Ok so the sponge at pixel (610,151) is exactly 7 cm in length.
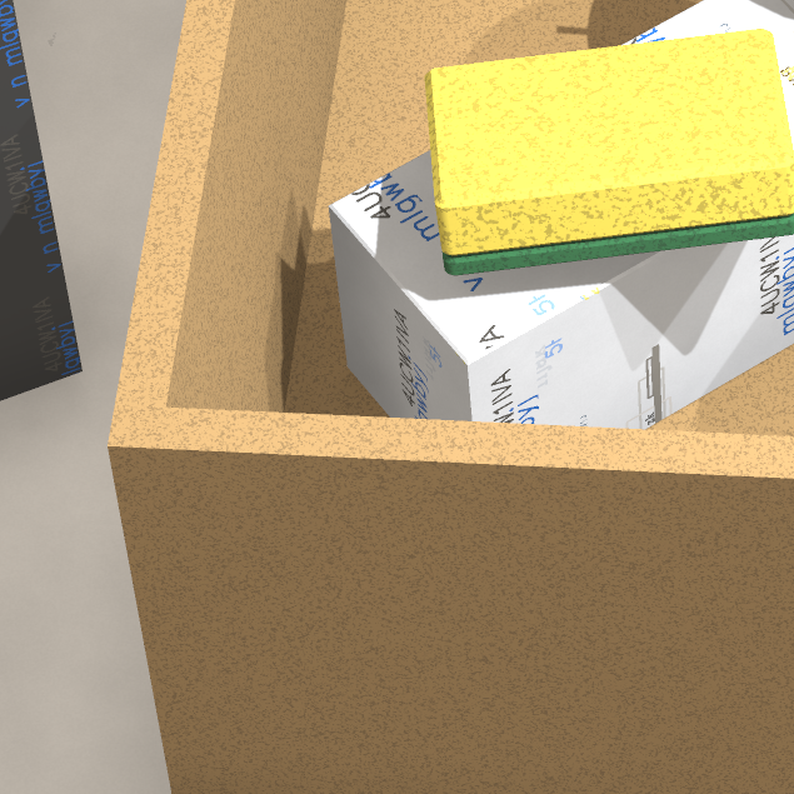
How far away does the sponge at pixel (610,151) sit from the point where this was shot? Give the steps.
True size = 7.0 cm (given)
Edges: (432, 173), (789, 130)
Apparent size = √((789 - 432)² + (173 - 130)²) = 360 px
Focal length ≈ 4970 px
Distance = focal length · true size / apparent size = 4970 · 7.0 / 360 = 96.6 cm
